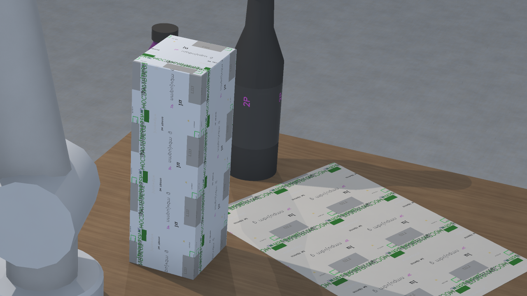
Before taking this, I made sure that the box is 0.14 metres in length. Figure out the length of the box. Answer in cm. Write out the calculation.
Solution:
Real span = 14.0 cm (from the question)
No estimate is needed, so the answer is 14.0 cm.
